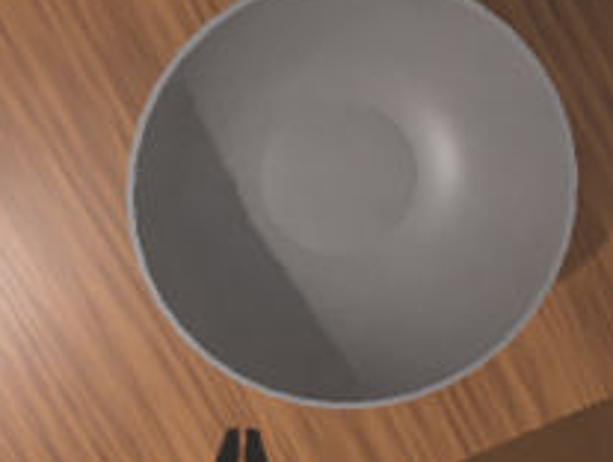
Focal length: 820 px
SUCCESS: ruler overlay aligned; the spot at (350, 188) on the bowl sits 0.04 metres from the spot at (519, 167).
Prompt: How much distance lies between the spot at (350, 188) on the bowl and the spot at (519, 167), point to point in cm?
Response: 4 centimeters.

